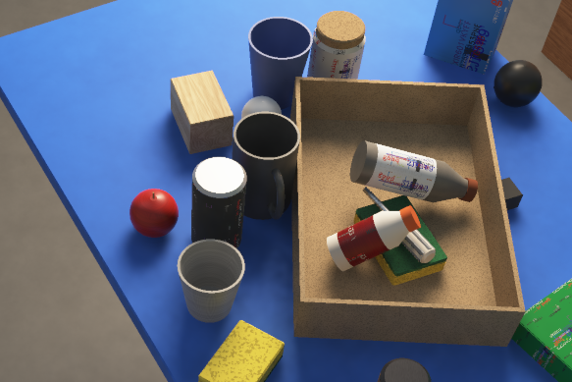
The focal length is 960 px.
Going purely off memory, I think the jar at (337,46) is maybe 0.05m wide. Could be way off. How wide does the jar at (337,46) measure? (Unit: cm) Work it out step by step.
Depth: about 132.4 cm
Opposite edges: (313, 42), (363, 49)
Apparent size = sqrt((363 - 313)^2 + (49 - 42)^2) = 50 px
Actual size = depth * apparent size / focal length = 132.4 * 50 / 960 = 6.9 cm
